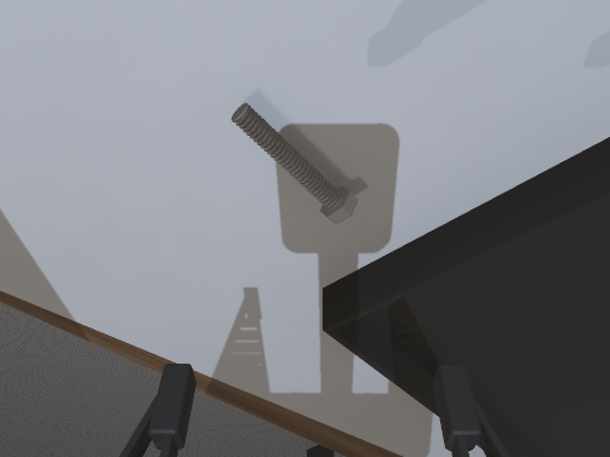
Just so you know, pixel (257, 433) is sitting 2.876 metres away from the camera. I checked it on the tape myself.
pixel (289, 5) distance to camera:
0.206 metres
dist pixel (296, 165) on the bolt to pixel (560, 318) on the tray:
0.215 metres
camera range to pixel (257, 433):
2.876 metres
